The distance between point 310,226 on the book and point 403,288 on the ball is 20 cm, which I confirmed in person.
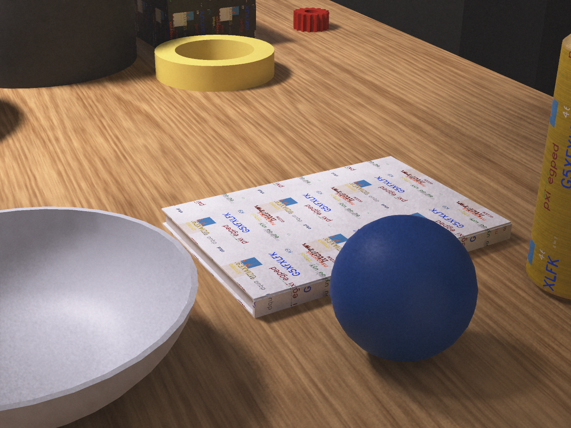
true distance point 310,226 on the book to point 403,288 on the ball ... 20 cm
